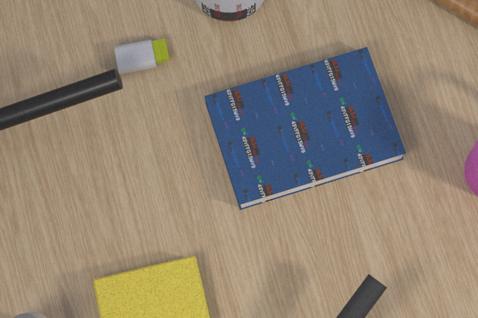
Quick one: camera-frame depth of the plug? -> around 1.26m
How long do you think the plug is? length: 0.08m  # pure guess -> around 0.05m
